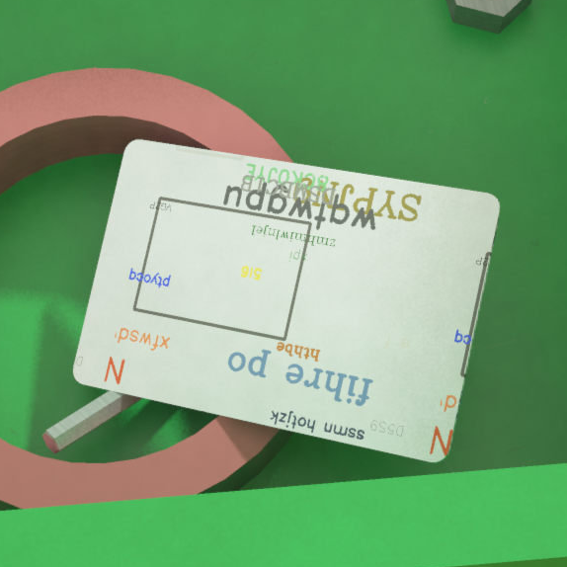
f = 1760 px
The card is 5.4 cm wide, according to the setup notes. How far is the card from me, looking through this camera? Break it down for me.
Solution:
Physical size ≈ 5.4 cm, as given
Edge pixels: (258, 422), (315, 167)
Apparent size = √((315 − 258)² + (422 − 167)²) = 261 px
Distance = focal length × physical size ÷ apparent size = 1760 × 5.4 ÷ 261 = 36.4 cm
